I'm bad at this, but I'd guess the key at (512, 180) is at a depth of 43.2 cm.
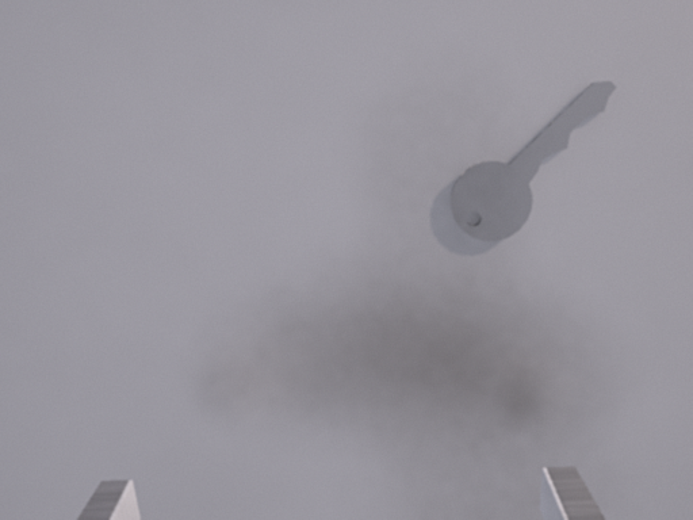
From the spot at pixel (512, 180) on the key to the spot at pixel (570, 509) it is 8.1 cm.
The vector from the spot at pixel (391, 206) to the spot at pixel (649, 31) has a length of 7.9 cm.
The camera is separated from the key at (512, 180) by 16.6 cm.
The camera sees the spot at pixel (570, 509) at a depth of 13.9 cm.
